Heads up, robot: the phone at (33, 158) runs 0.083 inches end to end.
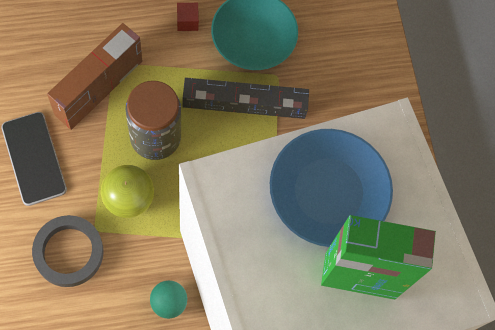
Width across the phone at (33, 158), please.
Maybe 2.8 inches.
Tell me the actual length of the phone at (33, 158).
It looks closer to 5.9 inches, so I'd double-check that 0.083 inches.
